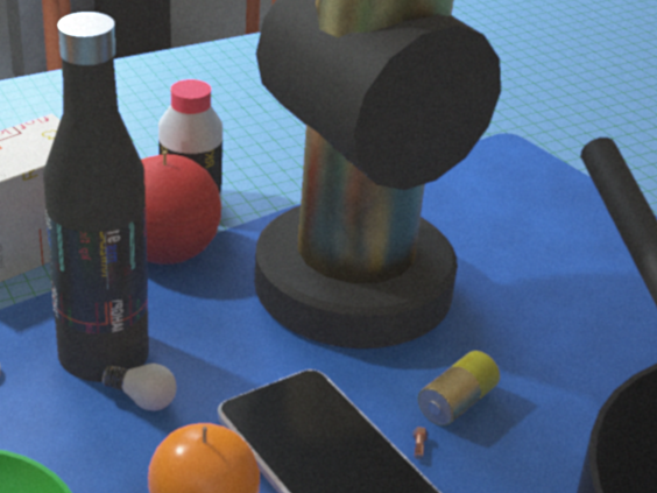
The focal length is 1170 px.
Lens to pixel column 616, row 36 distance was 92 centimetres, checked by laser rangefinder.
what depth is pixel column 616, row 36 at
92 centimetres.
